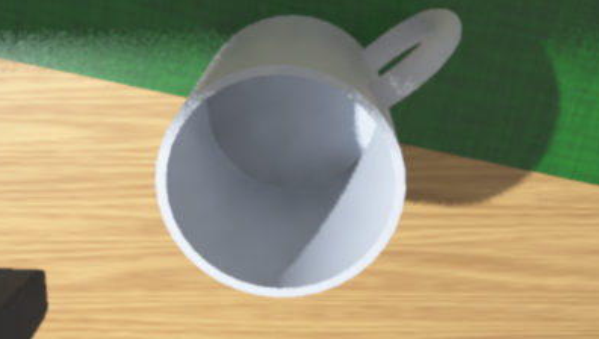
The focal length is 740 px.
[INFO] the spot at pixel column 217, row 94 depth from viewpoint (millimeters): 313
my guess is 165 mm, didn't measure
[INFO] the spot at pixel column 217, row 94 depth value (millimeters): 313
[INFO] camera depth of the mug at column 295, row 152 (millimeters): 321
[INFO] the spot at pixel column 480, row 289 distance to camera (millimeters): 347
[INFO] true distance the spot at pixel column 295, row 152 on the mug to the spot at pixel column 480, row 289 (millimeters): 109
